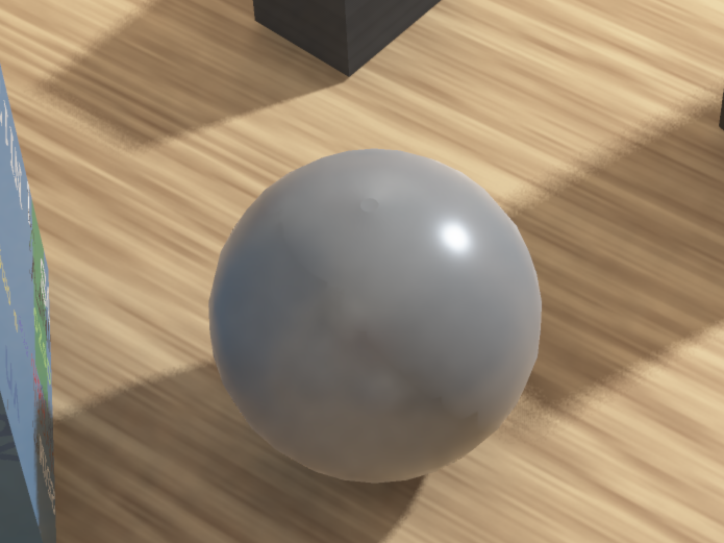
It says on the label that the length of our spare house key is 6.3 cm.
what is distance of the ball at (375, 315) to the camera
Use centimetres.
39.1 cm.
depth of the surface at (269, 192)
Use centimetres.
41.6 cm.
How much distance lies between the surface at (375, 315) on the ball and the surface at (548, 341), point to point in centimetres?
8 cm.
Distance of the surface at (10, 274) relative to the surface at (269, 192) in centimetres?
5.3 cm.
